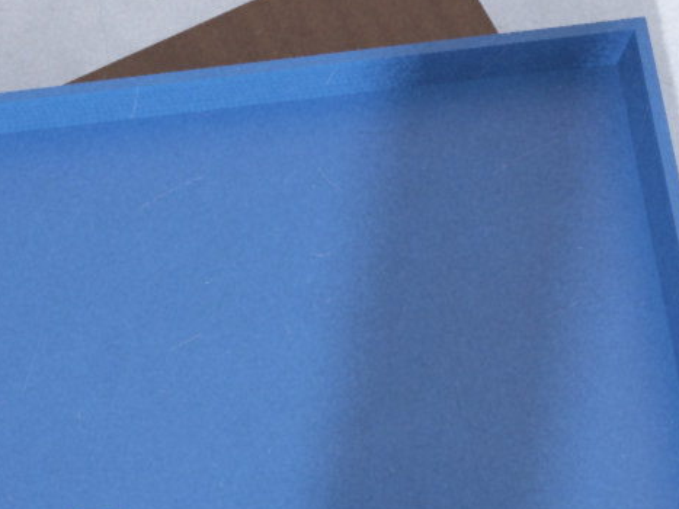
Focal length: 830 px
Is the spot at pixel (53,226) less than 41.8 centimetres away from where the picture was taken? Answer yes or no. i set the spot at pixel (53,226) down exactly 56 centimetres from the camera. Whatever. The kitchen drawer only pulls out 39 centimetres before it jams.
no
